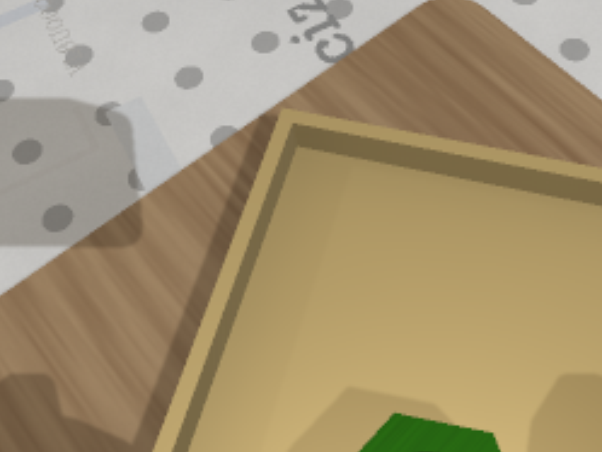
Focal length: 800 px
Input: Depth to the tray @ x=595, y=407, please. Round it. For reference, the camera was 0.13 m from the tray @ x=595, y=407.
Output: 0.13 m
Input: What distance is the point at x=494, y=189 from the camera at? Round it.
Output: 0.15 m
